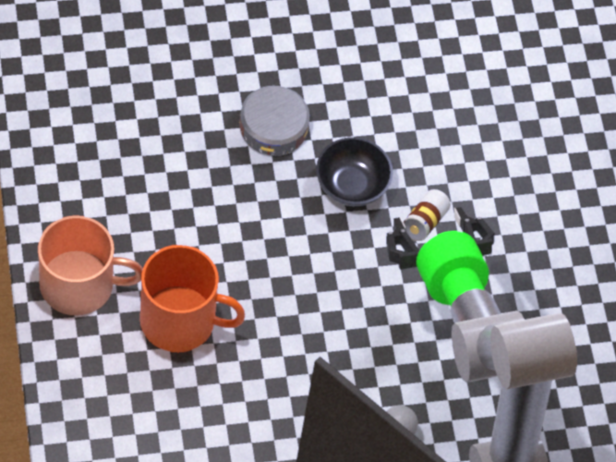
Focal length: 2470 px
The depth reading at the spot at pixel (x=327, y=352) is 2.9 m.
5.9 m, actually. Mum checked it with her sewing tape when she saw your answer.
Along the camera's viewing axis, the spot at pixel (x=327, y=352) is 5.9 m out.
